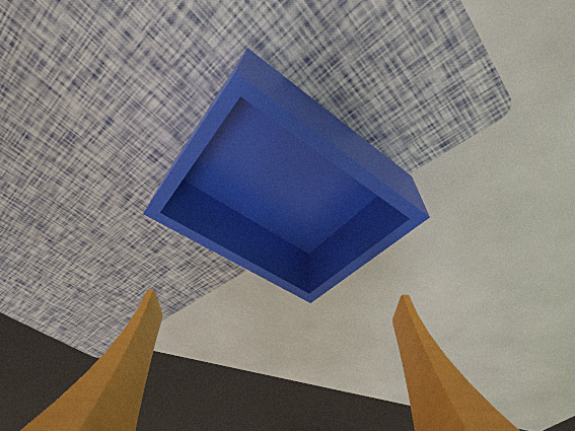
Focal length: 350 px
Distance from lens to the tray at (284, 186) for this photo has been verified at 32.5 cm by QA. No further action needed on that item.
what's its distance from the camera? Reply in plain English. Based on your figure, 32.5 cm.
